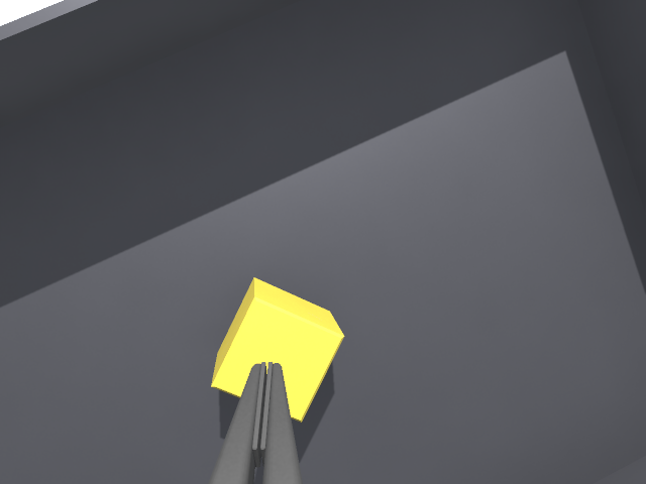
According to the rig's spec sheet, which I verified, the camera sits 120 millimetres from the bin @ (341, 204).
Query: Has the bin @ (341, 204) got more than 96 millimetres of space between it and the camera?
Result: yes
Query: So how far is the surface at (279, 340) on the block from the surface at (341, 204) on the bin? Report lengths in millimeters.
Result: approximately 38 millimetres
